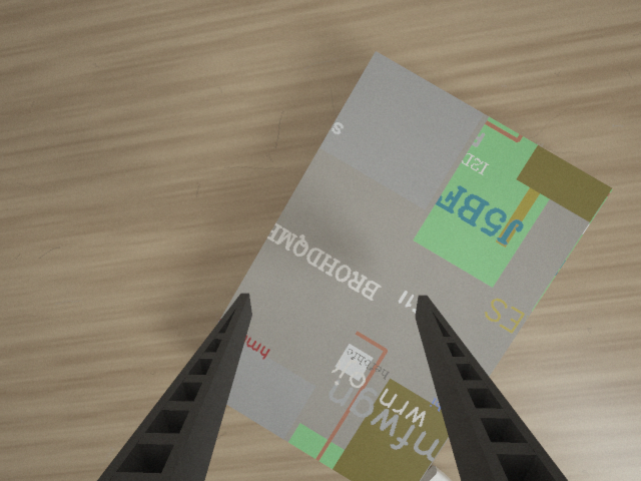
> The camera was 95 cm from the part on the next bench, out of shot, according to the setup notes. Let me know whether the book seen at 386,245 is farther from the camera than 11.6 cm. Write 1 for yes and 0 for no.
1
